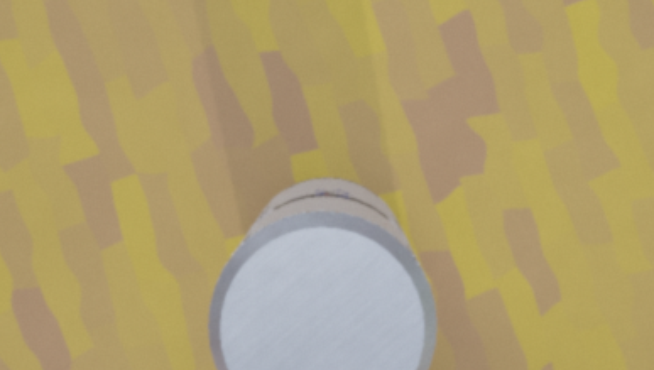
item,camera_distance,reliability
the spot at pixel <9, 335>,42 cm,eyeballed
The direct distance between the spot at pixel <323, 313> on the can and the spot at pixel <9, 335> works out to 18.6 cm.
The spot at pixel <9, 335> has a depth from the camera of 37.6 cm.
